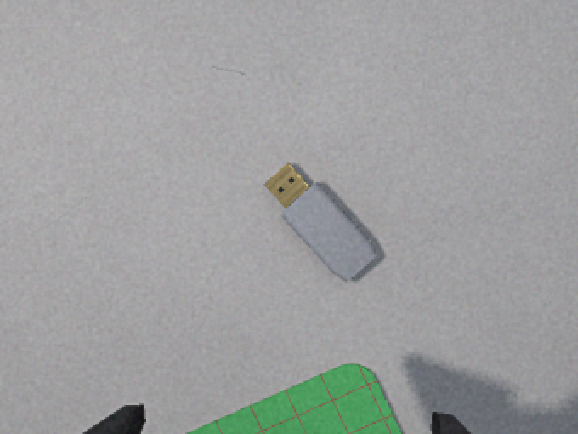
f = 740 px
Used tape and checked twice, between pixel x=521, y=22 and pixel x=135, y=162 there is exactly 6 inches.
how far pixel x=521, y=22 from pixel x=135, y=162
6 inches.
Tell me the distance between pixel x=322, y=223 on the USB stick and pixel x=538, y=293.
3 inches.
